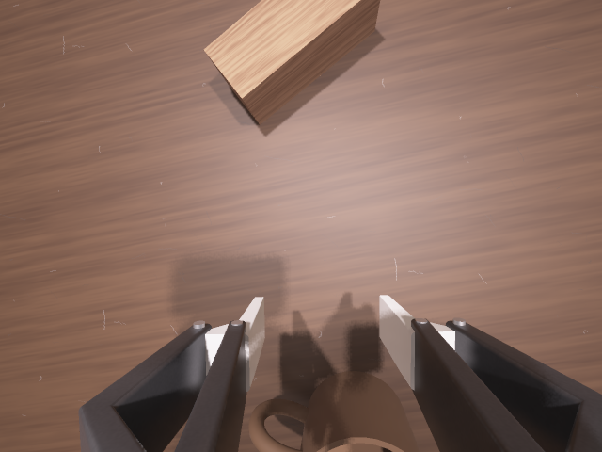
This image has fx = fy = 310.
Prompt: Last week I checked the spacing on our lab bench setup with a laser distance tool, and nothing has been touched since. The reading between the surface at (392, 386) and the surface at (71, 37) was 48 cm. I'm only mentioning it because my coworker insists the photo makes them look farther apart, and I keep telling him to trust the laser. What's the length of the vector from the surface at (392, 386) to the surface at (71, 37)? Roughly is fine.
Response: It's 48 cm.

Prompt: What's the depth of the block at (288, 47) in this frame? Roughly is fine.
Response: It's 25 cm away.

